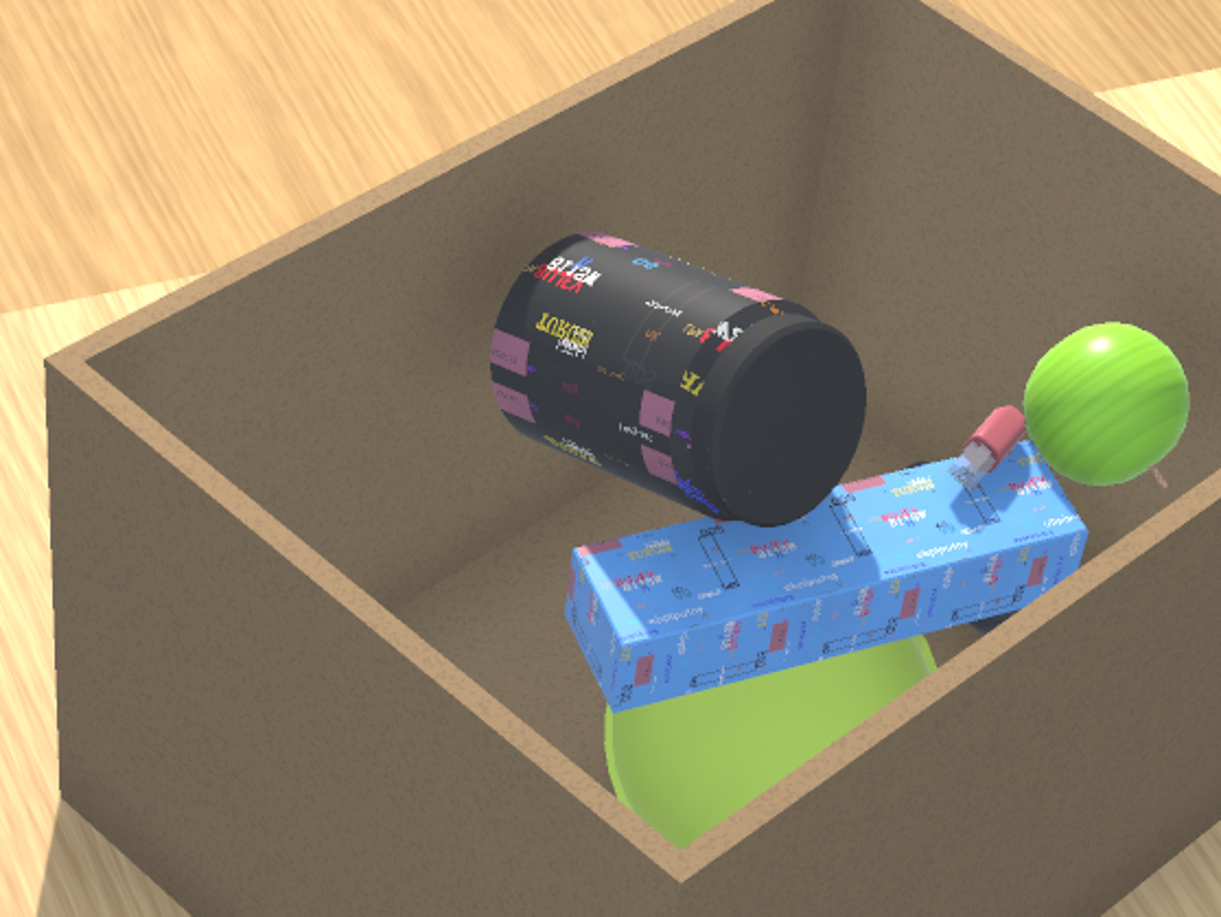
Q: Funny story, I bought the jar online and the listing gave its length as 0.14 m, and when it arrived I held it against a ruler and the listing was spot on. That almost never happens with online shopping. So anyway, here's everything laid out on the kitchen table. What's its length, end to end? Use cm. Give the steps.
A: Real span = 14.0 cm (from the question)
No estimate is needed, so the answer is 14.0 cm.
